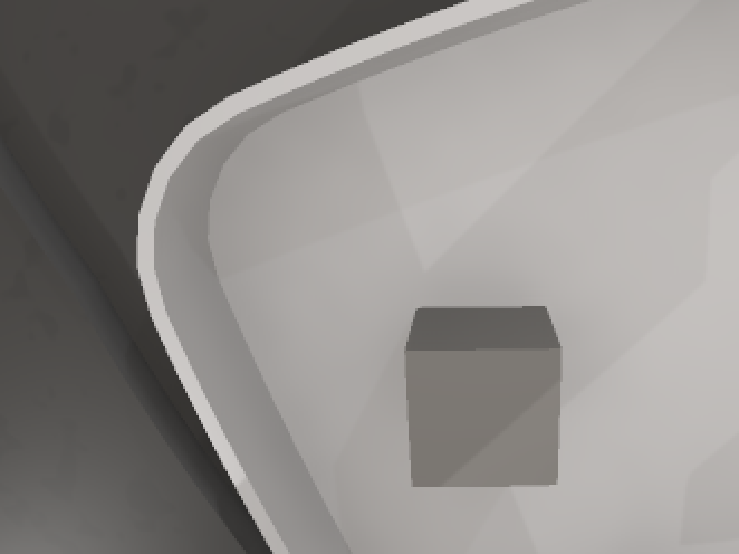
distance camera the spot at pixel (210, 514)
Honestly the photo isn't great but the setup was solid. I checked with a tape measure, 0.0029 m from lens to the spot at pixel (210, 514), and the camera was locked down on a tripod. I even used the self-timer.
That 0.0029 m doesn't fit this picture. I'd estimate 0.12 m.

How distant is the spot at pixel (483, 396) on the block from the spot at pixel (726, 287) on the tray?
0.04 m

